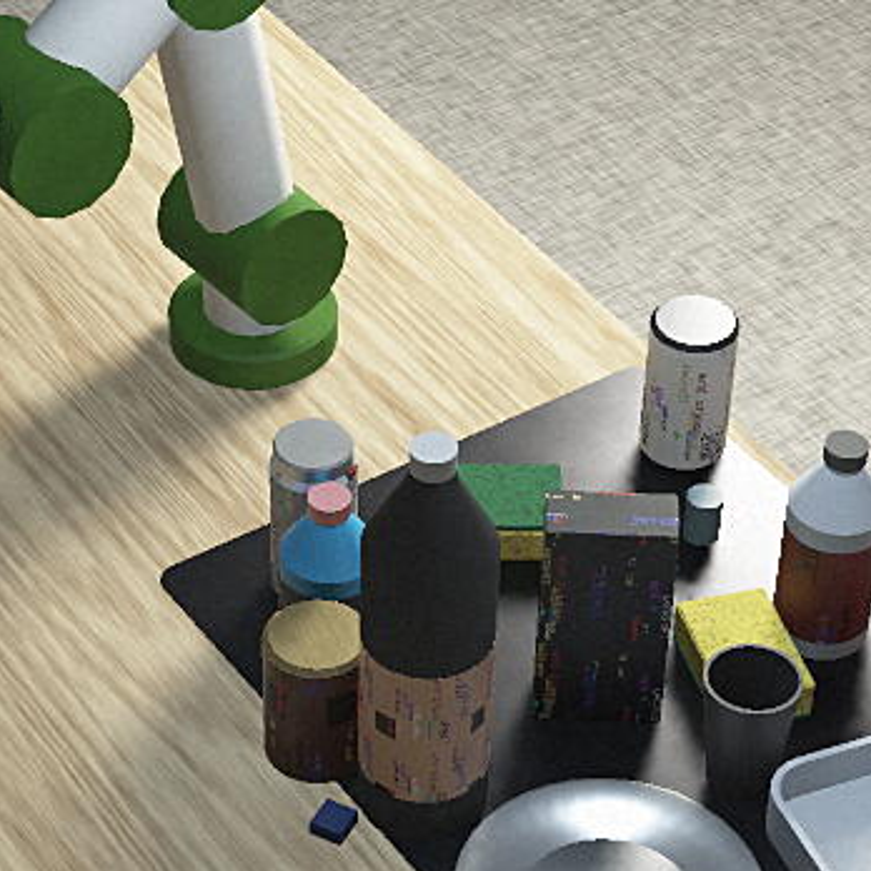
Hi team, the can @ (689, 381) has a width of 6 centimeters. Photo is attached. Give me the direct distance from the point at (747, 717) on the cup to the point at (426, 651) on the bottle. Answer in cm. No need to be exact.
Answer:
Around 22 centimeters.
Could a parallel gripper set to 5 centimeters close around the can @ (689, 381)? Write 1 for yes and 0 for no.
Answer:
0
